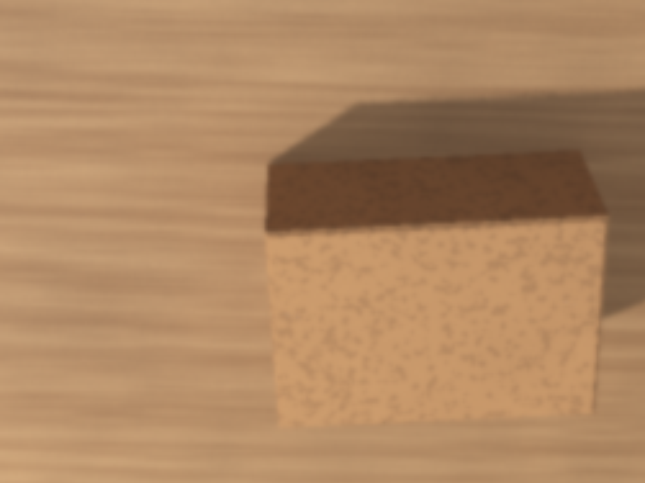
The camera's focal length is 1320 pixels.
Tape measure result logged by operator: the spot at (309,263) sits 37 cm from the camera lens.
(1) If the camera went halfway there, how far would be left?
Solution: Going by the figure you gave, it's 18.5 cm.
